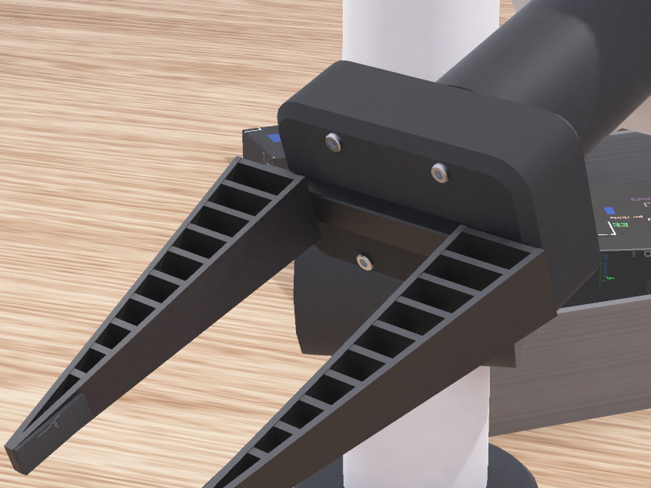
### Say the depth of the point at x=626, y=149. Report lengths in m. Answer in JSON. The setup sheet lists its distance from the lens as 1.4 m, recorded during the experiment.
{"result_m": 1.4}

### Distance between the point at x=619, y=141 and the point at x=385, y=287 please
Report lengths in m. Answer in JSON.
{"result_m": 0.56}

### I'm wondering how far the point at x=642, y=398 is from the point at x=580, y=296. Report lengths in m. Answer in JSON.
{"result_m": 0.11}

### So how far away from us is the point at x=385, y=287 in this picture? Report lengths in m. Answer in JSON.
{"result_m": 0.88}

